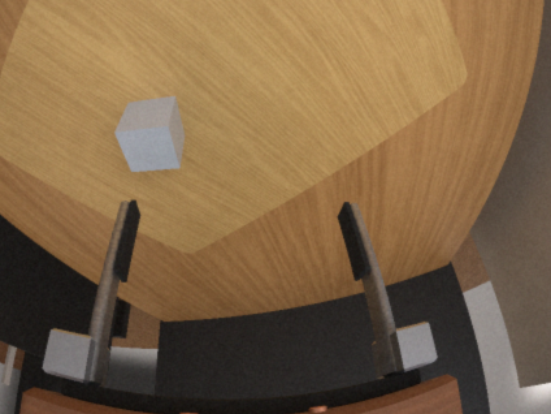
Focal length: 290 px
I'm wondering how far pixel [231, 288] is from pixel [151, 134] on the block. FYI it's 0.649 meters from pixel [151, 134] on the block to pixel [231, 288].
0.649 meters.

